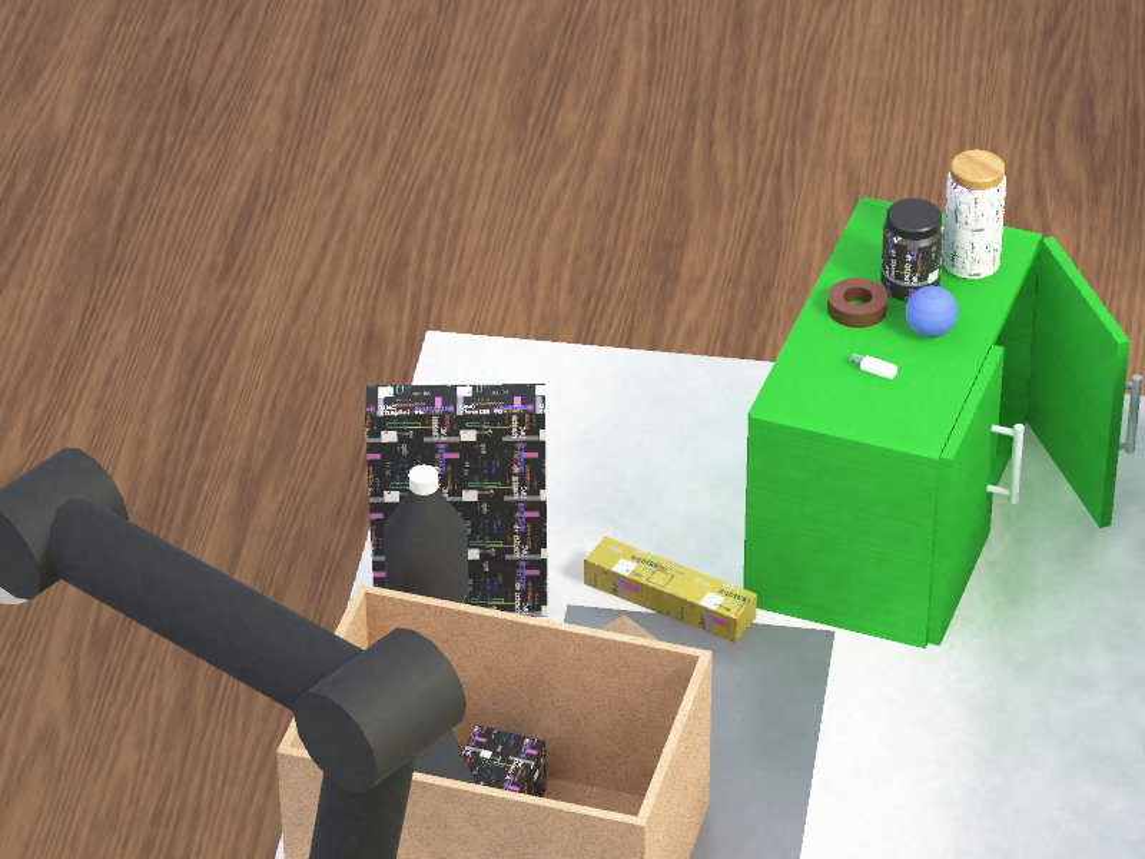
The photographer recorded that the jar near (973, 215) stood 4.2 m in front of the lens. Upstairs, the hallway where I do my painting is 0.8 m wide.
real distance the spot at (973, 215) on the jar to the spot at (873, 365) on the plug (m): 0.2
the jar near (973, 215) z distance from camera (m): 4.2
